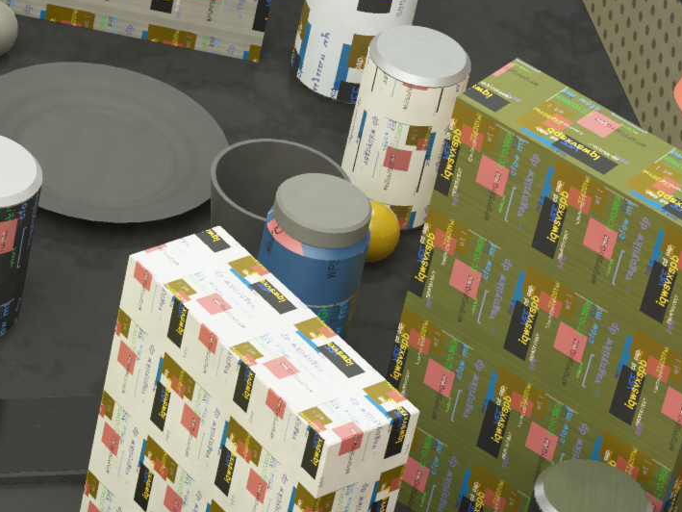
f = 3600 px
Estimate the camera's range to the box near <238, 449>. 1.88 meters
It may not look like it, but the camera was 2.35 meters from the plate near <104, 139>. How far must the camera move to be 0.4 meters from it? 1.95 meters
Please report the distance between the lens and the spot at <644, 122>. 2.96 meters
